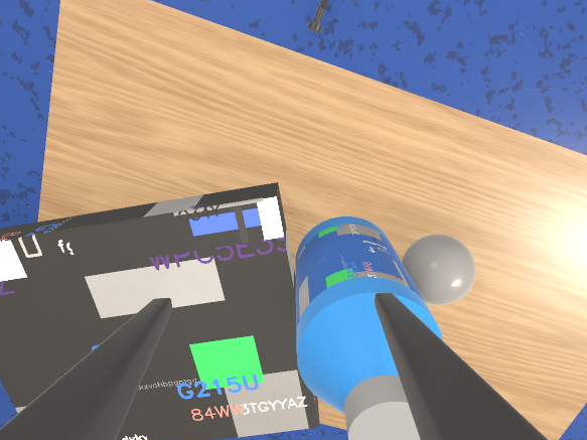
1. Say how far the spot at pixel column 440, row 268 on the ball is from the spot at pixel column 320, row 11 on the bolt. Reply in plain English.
Straight line: 15.2 cm.
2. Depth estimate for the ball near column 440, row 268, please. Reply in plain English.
The camera is 23.1 cm from the ball near column 440, row 268.
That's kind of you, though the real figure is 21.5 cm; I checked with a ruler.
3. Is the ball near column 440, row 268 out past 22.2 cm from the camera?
no
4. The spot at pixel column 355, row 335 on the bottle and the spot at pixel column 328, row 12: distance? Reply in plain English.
15.7 cm
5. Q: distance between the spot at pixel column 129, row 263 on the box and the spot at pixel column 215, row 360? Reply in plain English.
Straight line: 7.7 cm.
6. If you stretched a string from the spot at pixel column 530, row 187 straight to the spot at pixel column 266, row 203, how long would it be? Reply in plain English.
I get 15.2 cm.
